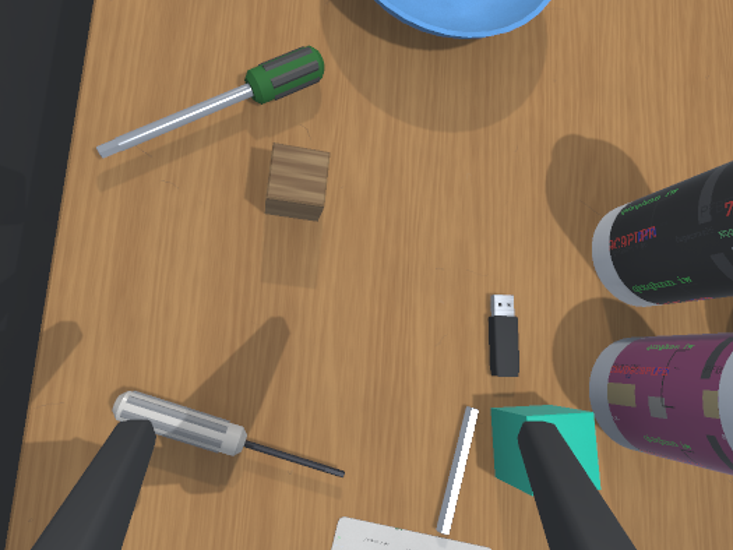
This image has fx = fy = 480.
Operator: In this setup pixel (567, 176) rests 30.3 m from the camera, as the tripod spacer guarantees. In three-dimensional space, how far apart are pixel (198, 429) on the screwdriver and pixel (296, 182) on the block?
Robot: About 12.5 centimetres.
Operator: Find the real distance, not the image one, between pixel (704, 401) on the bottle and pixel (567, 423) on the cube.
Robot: About 5.7 centimetres.
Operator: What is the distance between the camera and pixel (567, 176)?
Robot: I think there's been a mix-up: it looks like 30.3 centimetres, not 30.3 m.
